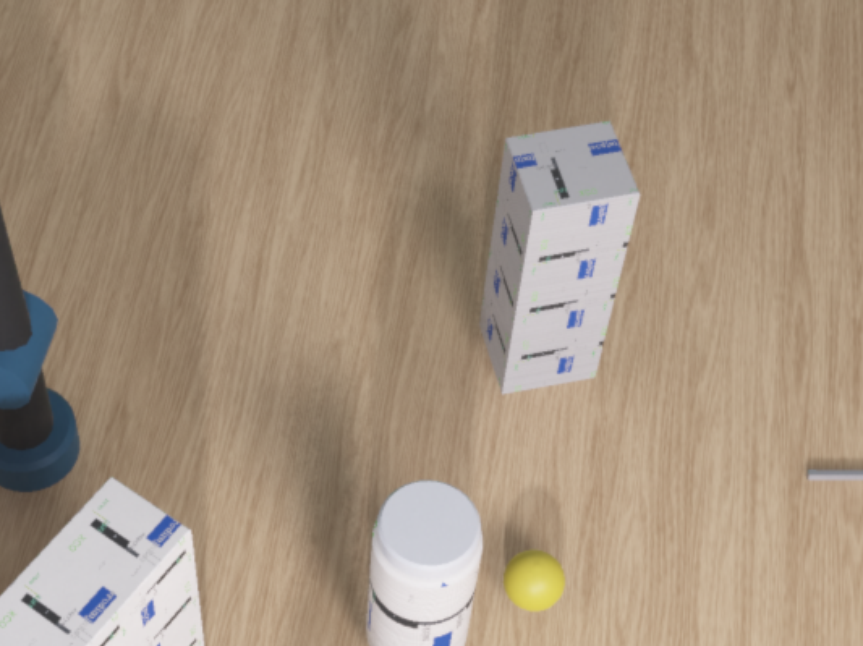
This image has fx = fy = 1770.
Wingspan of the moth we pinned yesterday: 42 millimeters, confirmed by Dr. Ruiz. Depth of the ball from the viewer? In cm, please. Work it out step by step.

Actual span ~ 3.8 cm
Edges: (504, 581), (564, 581)
Span in the image = 564 - 504 = 60 px
Distance from the camera = focal length * actual span / span in the image = 1770 * 3.8 / 60 = 112.1 cm
